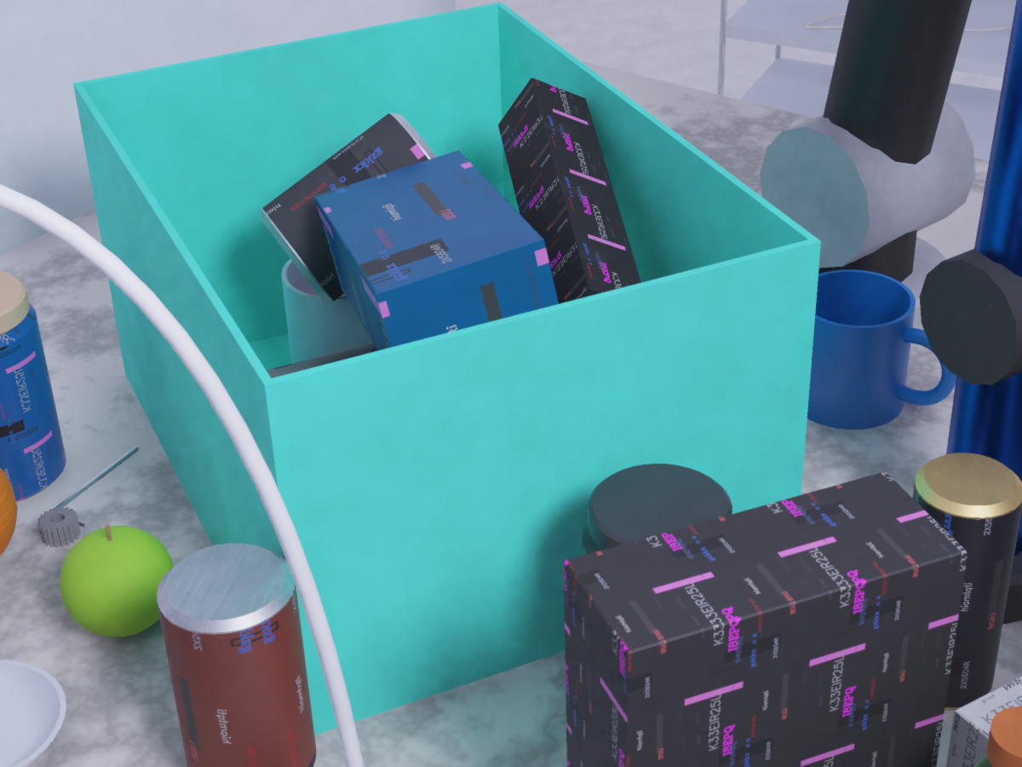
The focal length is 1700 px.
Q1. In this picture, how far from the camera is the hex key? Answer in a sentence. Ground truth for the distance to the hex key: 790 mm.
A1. The depth is 790 mm.

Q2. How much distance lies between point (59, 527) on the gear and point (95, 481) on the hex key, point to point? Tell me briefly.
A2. 47 mm

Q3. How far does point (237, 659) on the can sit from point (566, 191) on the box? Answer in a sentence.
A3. I get 254 mm.

